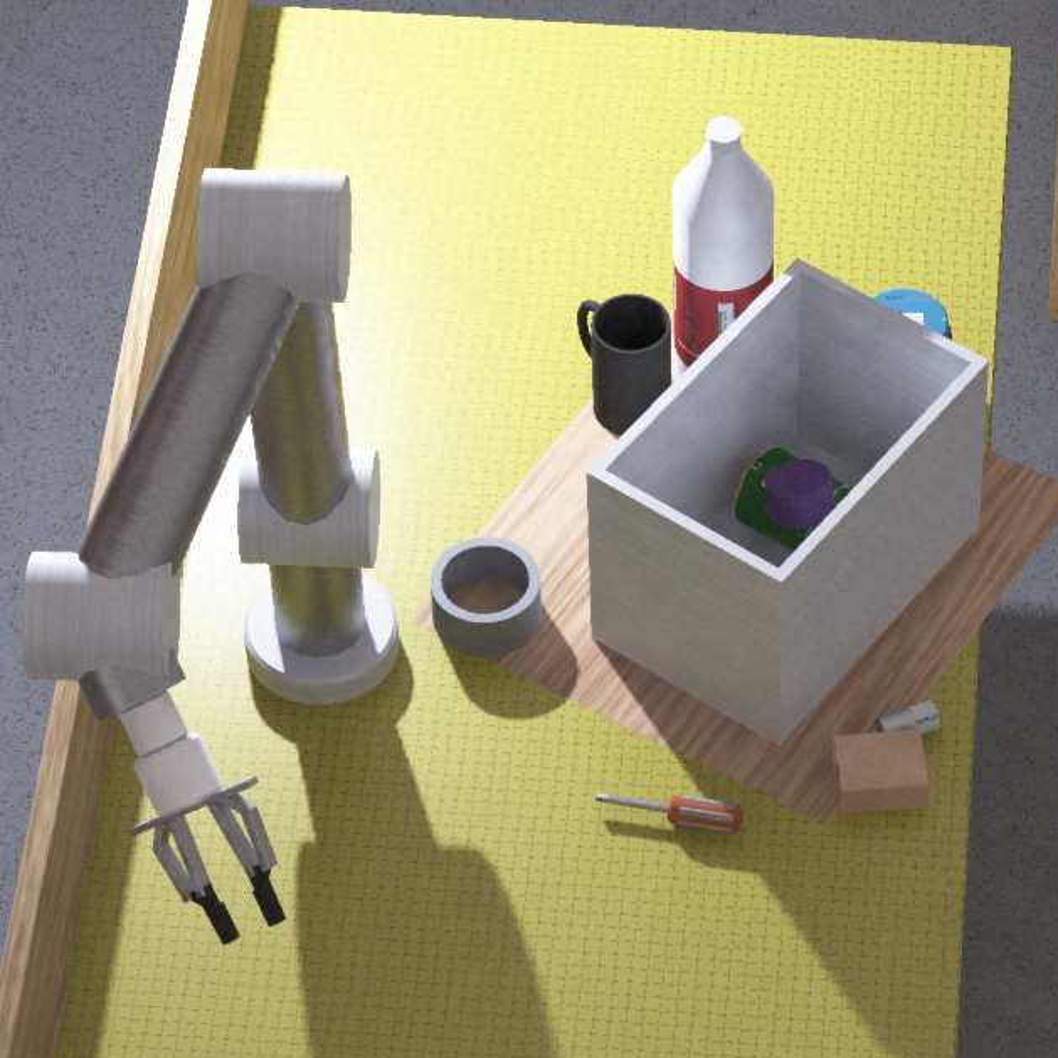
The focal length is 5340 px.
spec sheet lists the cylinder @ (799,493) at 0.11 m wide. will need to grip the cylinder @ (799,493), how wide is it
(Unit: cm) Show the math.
Physical span ≈ 11.0 cm (given)
There's nothing to calculate: the width is 11.0 cm.
